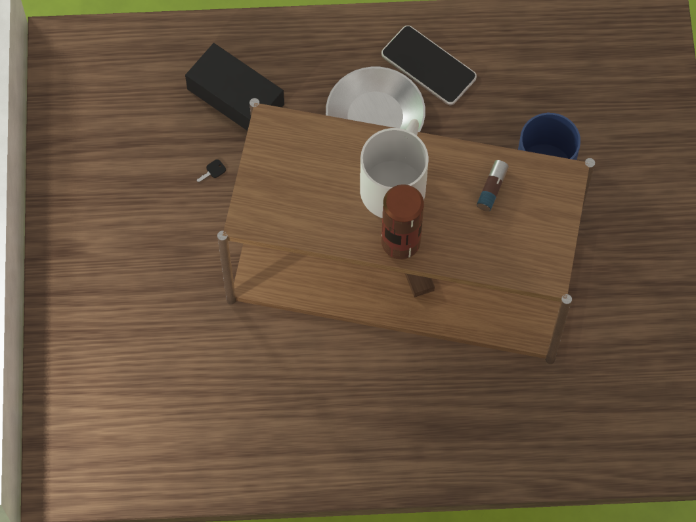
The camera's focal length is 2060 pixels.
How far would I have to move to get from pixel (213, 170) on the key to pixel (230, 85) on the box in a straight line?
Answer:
13 centimetres.
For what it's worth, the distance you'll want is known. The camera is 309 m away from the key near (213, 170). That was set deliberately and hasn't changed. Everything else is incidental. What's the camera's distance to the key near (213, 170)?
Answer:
It looks closer to 309 centimetres, so I'd double-check that 309 m.
